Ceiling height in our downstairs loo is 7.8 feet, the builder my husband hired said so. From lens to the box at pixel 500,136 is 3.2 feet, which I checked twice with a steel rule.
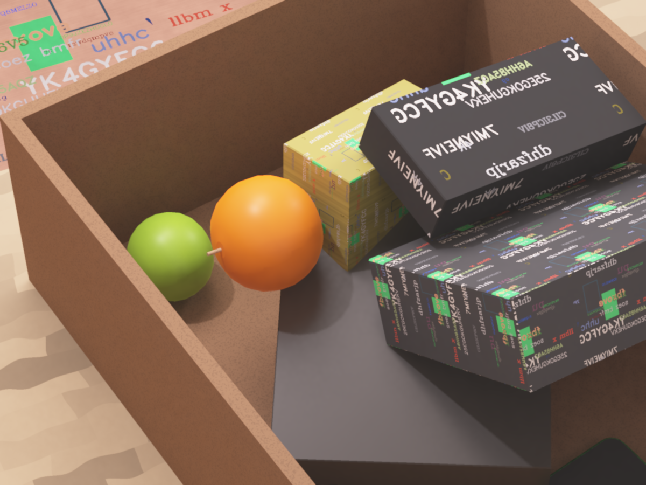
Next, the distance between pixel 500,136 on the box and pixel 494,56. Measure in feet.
Approximately 0.6 feet.
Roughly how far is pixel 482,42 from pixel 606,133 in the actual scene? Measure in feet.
Approximately 0.6 feet.
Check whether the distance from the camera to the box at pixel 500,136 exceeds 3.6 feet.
No.
